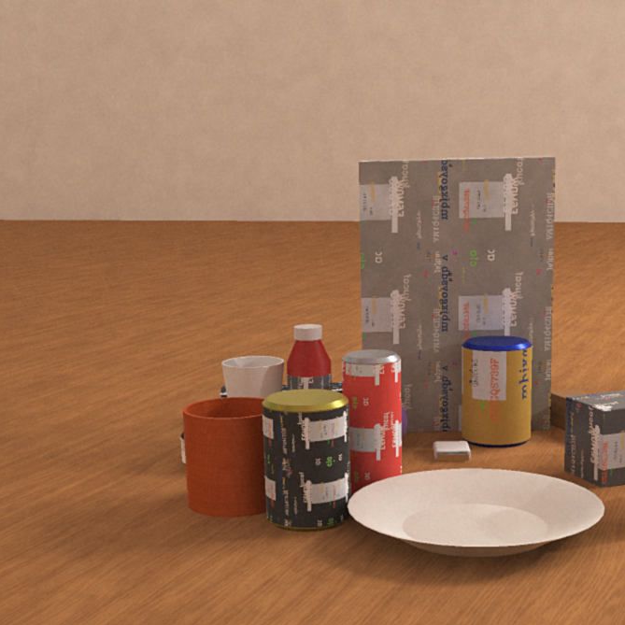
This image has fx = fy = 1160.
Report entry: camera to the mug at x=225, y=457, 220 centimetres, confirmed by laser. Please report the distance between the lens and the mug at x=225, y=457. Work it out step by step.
Distance ≈ 220.0 cm (as stated)
Answer: 220.0 cm
